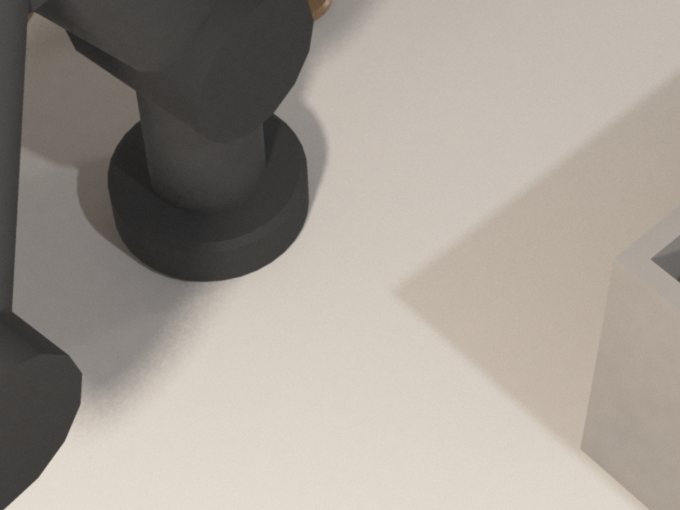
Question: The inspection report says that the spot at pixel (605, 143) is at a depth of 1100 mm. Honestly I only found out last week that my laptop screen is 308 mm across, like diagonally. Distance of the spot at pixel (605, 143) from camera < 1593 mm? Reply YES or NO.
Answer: YES

